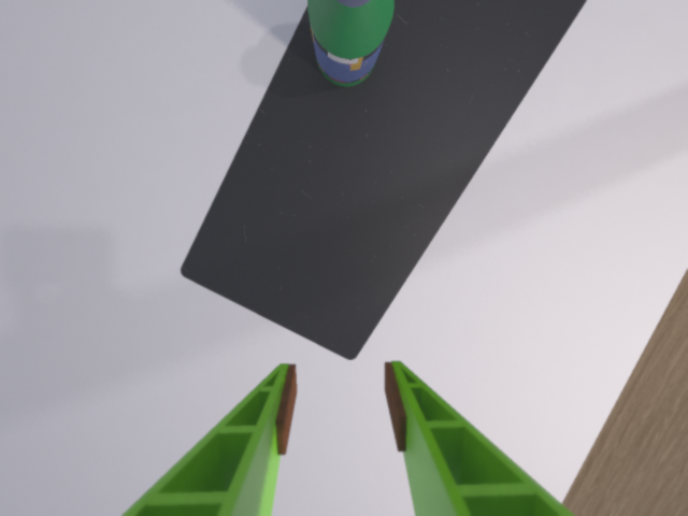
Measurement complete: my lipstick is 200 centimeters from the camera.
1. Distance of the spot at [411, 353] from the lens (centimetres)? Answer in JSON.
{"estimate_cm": 43}
